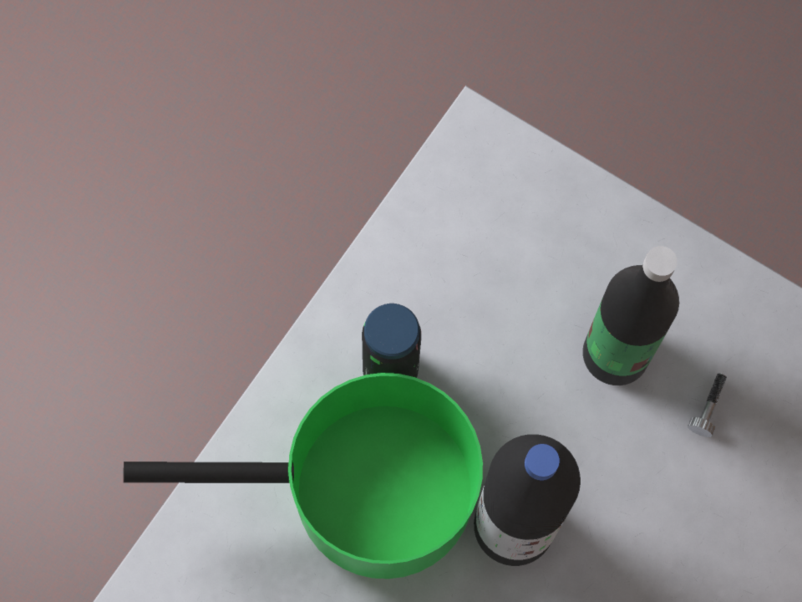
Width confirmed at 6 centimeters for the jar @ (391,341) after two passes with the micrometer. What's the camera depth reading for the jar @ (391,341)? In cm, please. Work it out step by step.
Physical size ~ 6.0 cm (your figure)
Edges: (361, 338), (420, 341)
Size in pixels = sqrt((420 - 361)**2 + (341 - 338)**2) = 59 px
Focal length ~ 1600 px
Depth = focal length * physical size / size in pixels = 1600 * 6.0 / 59 = 162.7 cm
